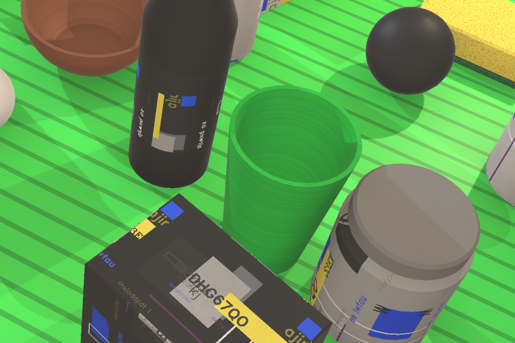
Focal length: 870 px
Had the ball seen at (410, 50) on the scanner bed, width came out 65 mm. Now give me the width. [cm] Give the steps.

Physical size ≈ 6.5 cm (given)
Answer: 6.5 cm
